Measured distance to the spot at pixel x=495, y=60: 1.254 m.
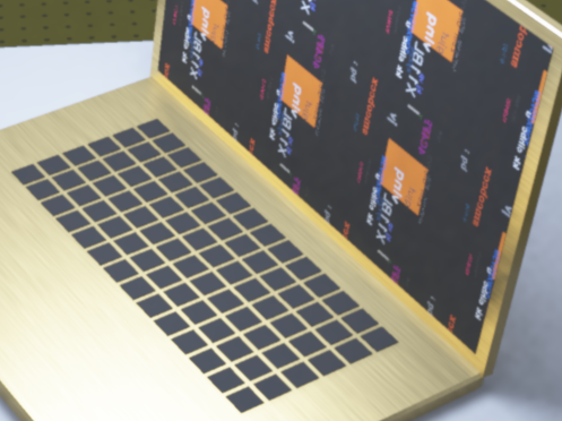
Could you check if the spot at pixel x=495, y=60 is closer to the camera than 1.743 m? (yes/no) yes
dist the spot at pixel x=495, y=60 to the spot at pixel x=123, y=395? 0.342 m
